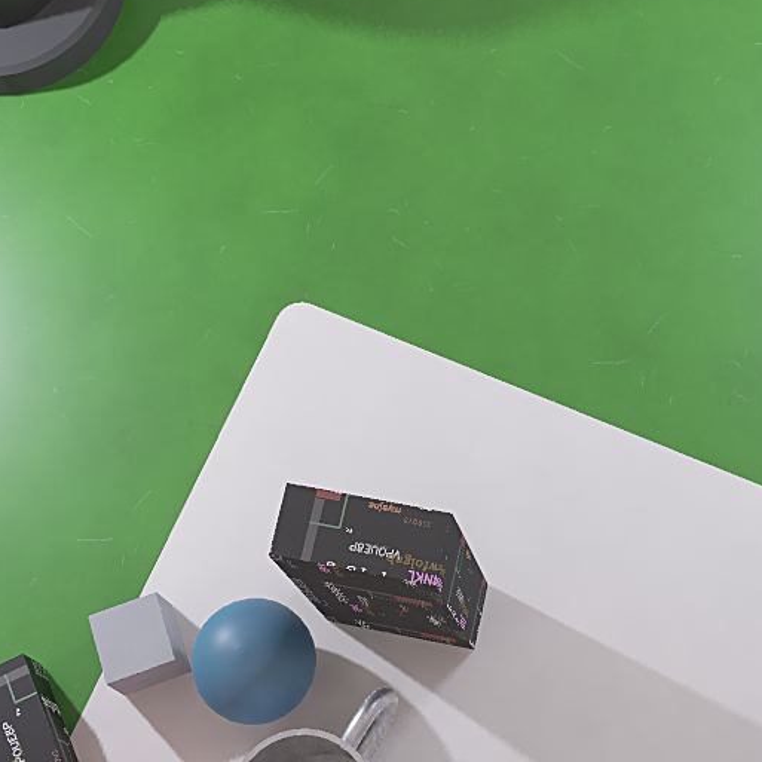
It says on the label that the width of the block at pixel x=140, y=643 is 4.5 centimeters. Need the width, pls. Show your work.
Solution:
True size = 4.5 cm (given)
So the width is 4.5 cm.
